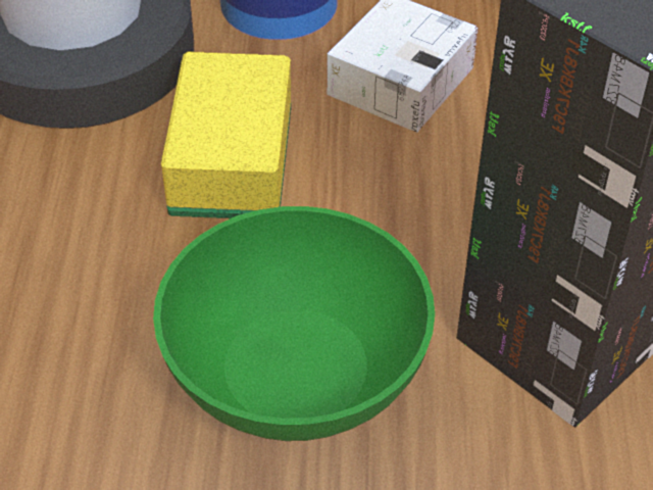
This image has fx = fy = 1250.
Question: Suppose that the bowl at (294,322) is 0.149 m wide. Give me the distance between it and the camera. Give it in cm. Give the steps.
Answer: Physical size ≈ 14.9 cm (given)
Opposite edges: (154, 323), (434, 323)
Size in the image = 434 - 154 = 280 px
Depth = focal length × physical size / size in the image = 1250 × 14.9 / 280 = 66.5 cm
